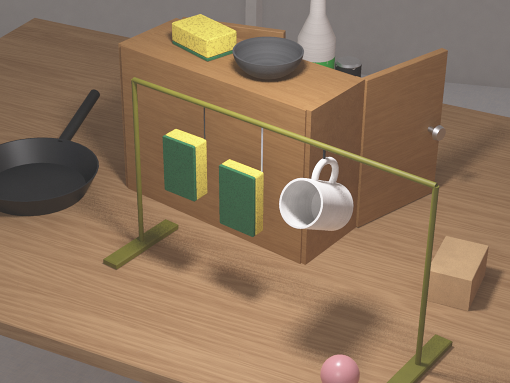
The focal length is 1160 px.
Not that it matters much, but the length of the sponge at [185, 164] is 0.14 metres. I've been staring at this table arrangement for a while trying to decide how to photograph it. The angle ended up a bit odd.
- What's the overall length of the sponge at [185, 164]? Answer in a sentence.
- That's given as 0.14 metres.
